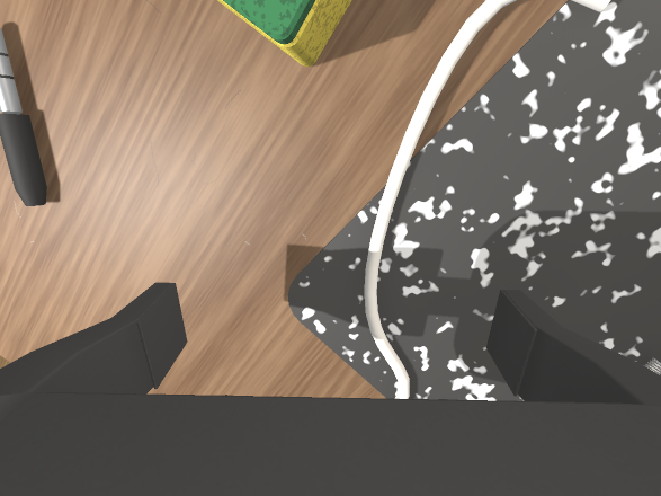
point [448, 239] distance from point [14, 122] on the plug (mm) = 171
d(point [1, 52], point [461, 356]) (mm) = 211
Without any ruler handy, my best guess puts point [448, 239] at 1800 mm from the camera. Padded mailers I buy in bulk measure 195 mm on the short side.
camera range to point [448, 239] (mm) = 127
